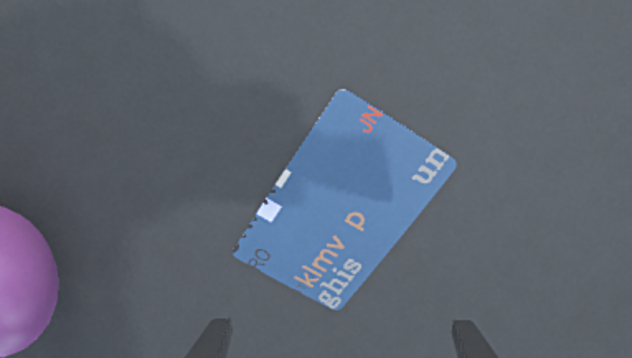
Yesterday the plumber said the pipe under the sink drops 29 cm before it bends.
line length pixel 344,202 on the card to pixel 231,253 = 5.4 cm
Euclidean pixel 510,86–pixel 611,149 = 5.2 cm
